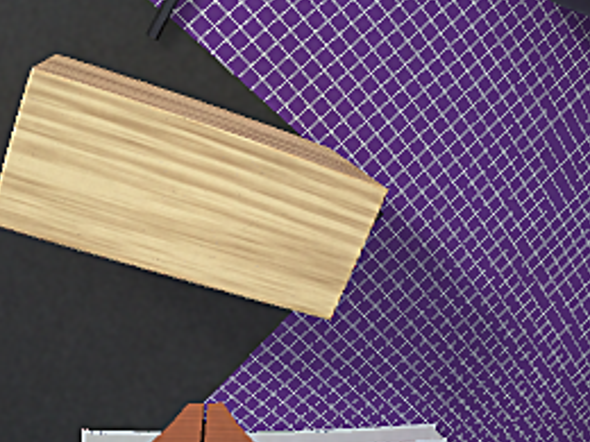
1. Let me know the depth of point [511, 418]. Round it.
Point [511, 418] is at a depth of 39 centimeters.
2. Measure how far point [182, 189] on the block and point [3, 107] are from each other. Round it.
A string stretched from point [182, 189] on the block to point [3, 107] would measure 11 centimeters.
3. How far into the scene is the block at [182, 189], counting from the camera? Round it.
The distance between the lens and the block at [182, 189] is 21 centimeters.
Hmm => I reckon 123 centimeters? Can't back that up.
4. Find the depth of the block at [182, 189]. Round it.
Relative to the camera, the block at [182, 189] sits at a depth of 21 centimeters.
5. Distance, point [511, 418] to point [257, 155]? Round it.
From point [511, 418] to point [257, 155] it is 28 centimeters.
